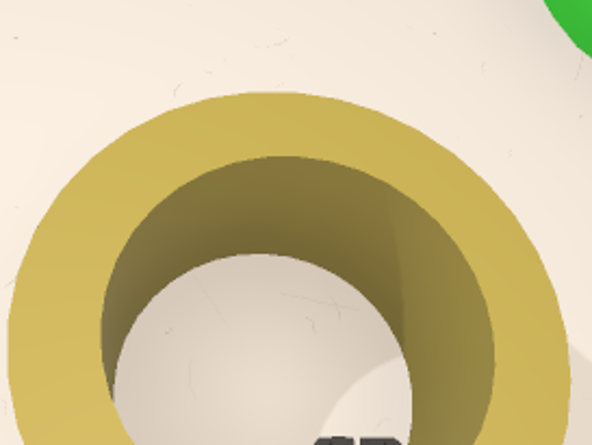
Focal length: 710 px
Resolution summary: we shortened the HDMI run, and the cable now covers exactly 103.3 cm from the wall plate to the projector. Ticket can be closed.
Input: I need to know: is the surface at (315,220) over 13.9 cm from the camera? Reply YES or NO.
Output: YES.
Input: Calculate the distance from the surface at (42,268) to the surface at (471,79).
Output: Approximately 15.6 cm.
